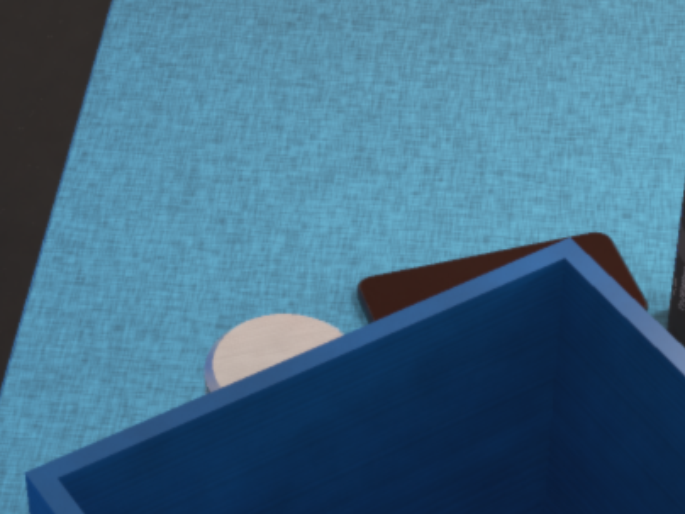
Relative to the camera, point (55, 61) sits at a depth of 117.3 inches.
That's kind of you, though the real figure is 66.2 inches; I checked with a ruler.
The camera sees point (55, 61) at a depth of 66.2 inches.
